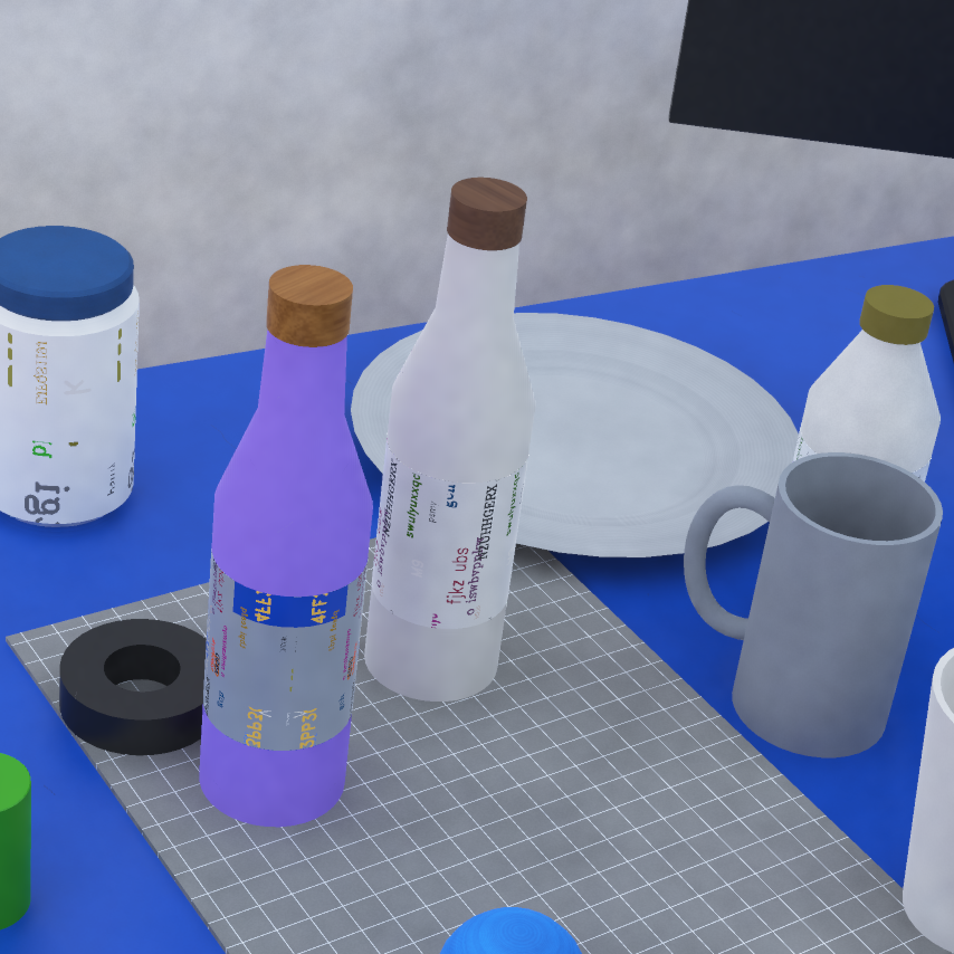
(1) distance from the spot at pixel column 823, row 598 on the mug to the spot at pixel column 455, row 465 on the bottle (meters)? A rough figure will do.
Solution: about 0.17 meters
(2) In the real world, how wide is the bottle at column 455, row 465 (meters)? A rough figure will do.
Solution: about 0.06 meters
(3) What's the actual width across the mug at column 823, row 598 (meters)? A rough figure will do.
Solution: about 0.11 meters
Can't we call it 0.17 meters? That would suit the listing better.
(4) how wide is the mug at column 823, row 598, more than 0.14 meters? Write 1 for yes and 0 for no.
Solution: 0
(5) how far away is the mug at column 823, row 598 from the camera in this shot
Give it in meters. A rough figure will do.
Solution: about 0.93 meters
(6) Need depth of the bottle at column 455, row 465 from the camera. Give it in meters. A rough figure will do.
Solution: about 0.9 meters
